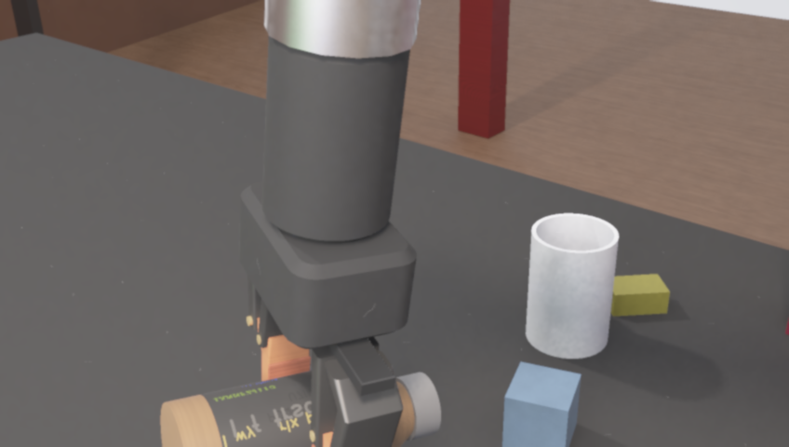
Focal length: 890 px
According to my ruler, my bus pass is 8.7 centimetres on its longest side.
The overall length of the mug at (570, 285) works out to 11.3 centimetres.
